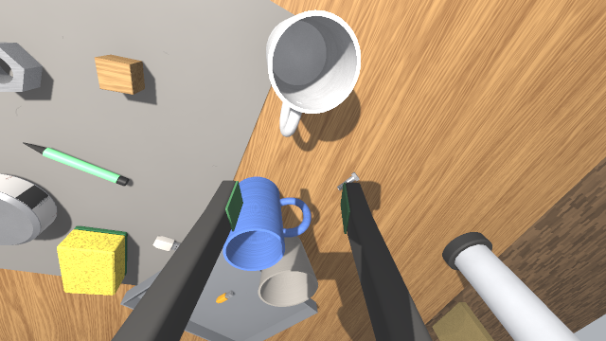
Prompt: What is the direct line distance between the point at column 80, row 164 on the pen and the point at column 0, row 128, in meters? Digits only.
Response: 0.075

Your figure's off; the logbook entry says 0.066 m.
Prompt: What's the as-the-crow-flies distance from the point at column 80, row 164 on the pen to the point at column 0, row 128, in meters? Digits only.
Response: 0.066

